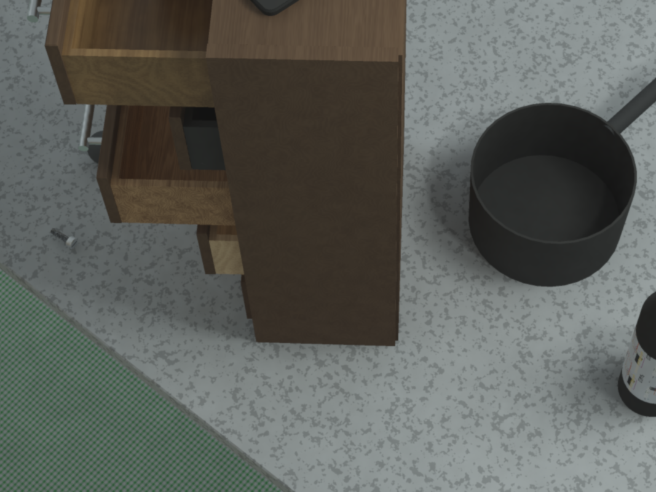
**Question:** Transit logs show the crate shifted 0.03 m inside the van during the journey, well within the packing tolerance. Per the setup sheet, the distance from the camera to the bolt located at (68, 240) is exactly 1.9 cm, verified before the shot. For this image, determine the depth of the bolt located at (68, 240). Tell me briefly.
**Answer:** 1.9 cm can't be right. It looks like about 1.9 m.

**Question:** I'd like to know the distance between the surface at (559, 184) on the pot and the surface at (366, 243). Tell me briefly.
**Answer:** That's roughly 0.42 m.

